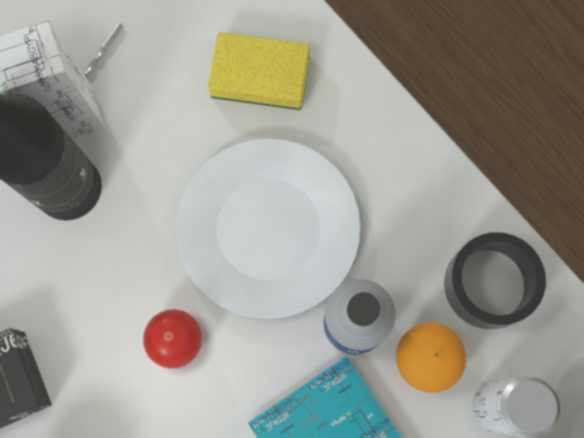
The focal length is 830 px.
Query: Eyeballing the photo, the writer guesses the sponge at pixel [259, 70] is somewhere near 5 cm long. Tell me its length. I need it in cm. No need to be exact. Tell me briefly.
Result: 11 cm, roughly.
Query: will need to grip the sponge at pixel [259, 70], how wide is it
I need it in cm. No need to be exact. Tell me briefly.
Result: Somewhere near 7 cm.
